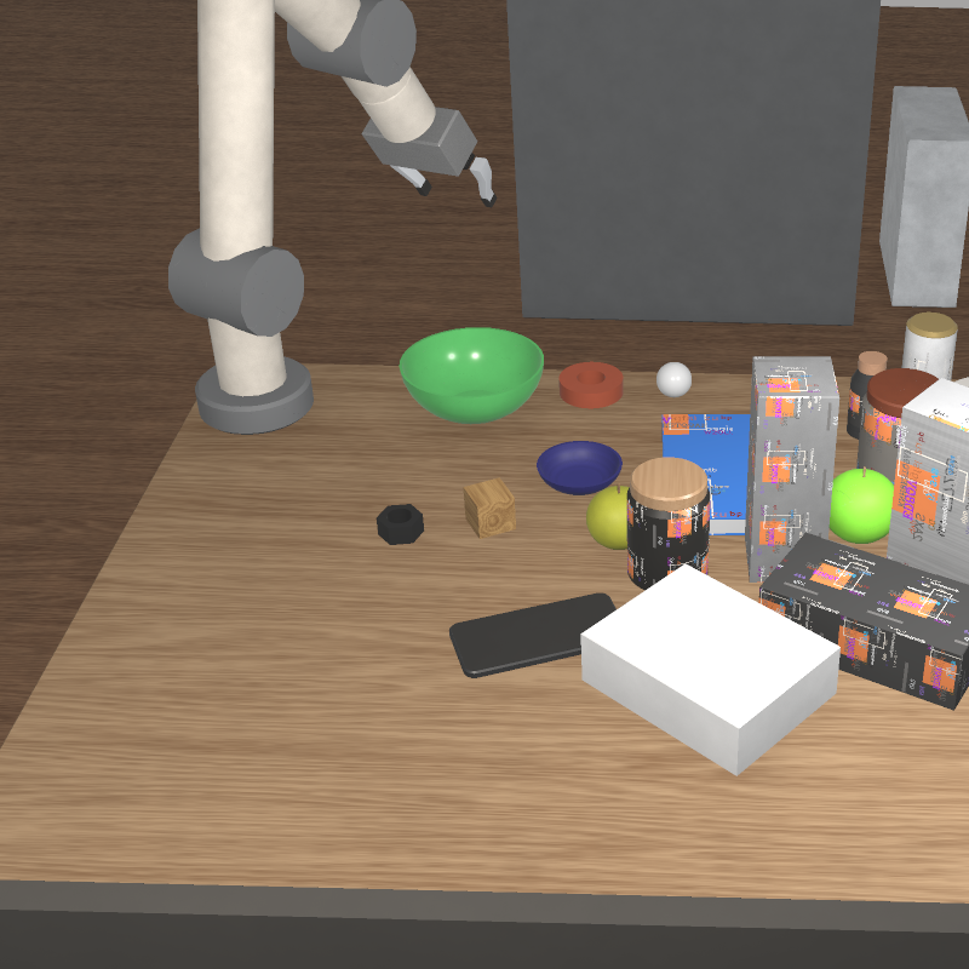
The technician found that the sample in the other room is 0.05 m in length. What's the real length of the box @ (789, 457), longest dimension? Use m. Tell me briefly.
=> The true length of the box @ (789, 457), not its pixel size, is 0.18 m.
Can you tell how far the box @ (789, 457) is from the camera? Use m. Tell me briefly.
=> The camera sees the box @ (789, 457) at a depth of 1.36 m.
